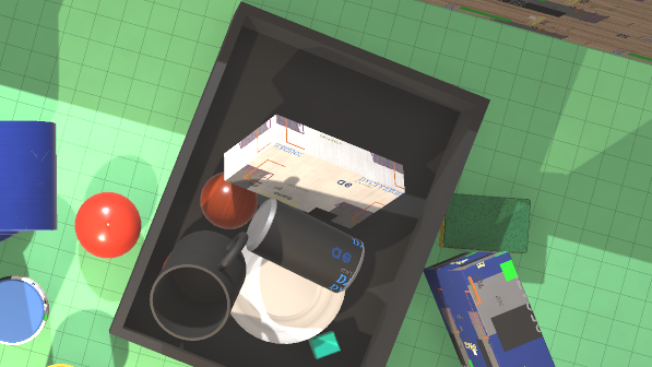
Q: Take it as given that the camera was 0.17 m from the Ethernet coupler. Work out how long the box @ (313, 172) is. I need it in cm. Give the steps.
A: Distance ≈ 246.3 cm
Endpoints: (239, 143), (390, 200)
Apparent size = √((390 − 239)² + (200 − 143)²) = 161 px
Focal length ≈ 2190 px
True size = distance × apparent size / focal length = 246.3 × 161 / 2190 = 18.1 cm
